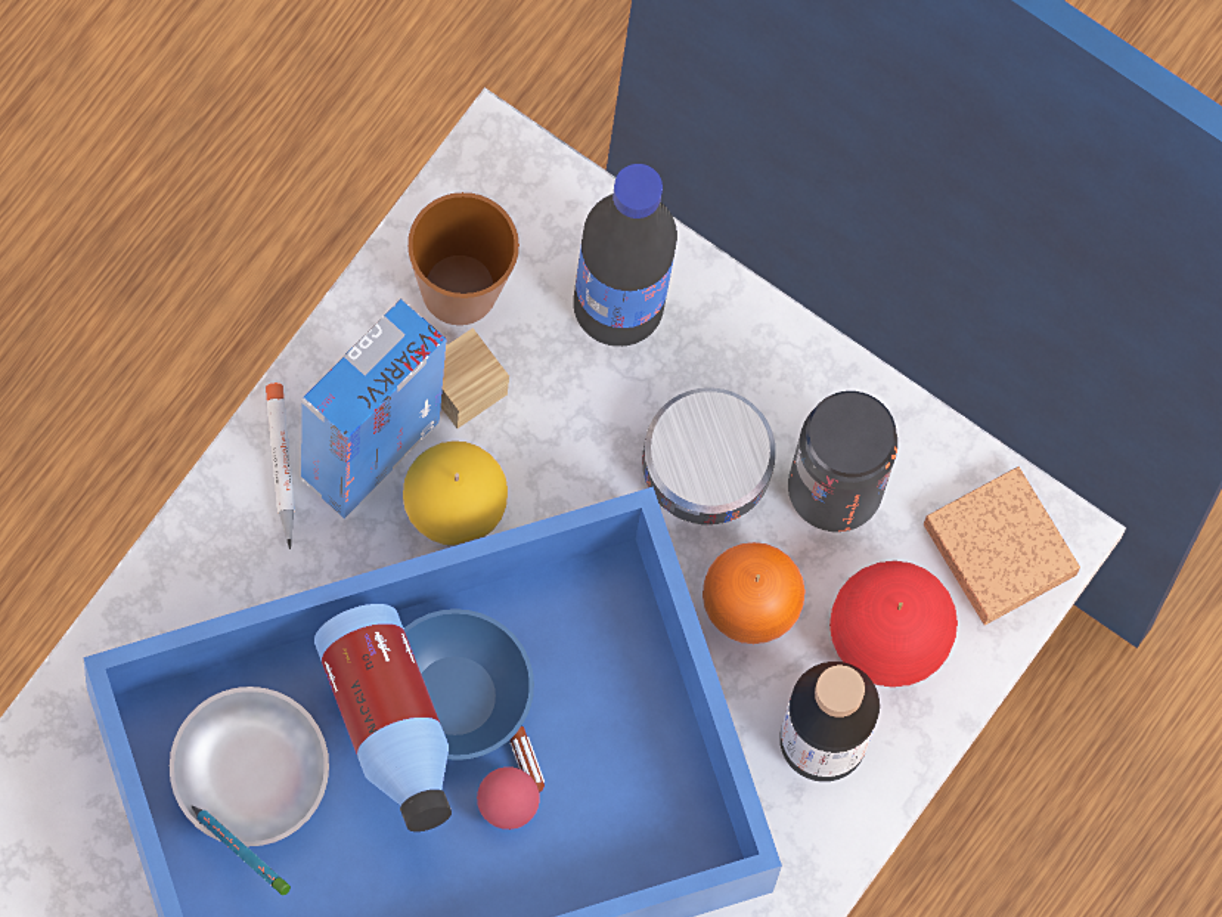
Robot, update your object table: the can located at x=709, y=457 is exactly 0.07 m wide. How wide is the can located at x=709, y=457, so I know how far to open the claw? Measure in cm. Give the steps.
Physical size = 7.0 cm (your figure)
No estimate is needed, so the answer is 7.0 cm.
